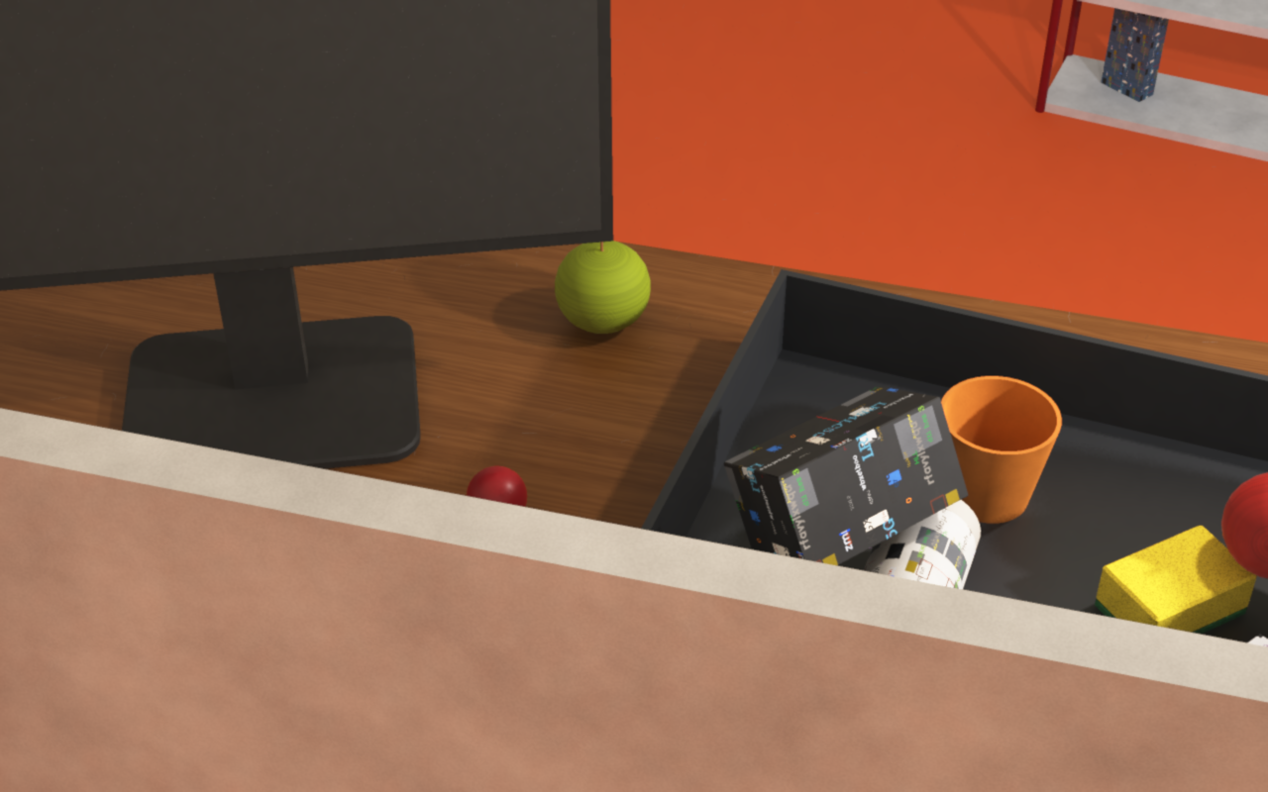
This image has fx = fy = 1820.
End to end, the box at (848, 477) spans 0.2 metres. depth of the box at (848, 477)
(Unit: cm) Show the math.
True span = 20.0 cm (as stated)
Edges: (746, 530), (948, 431)
Span in the image = √((948 − 746)² + (530 − 431)²) = 225 px
Distance = focal length × true span ÷ span in the image = 1820 × 20.0 ÷ 225 = 161.8 cm
